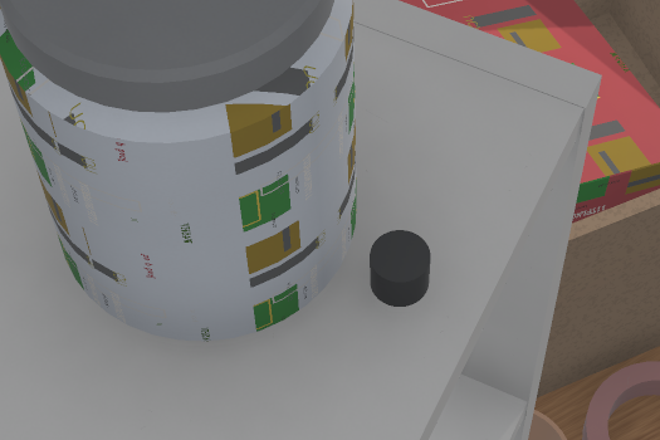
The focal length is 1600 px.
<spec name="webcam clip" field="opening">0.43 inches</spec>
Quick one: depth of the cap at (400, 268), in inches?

17.5

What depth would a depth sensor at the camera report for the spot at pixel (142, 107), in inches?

14.1

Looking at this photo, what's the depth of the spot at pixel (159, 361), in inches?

17.6

